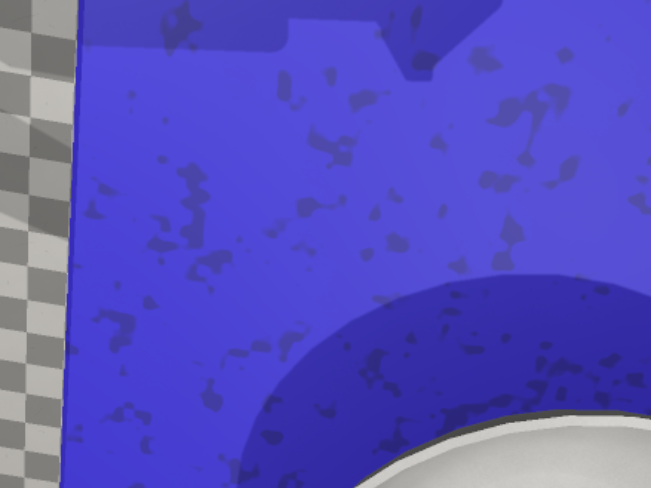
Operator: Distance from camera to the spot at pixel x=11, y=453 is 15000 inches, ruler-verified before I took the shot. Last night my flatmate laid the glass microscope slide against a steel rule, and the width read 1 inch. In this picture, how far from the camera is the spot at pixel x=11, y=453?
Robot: I think there's been a mix-up: it looks like 47.7 inches, not 15000 inches.
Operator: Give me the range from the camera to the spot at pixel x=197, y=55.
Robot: 8.6 inches
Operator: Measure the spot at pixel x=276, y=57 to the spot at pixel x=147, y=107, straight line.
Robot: 1.4 inches
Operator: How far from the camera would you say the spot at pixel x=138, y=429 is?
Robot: 10.6 inches
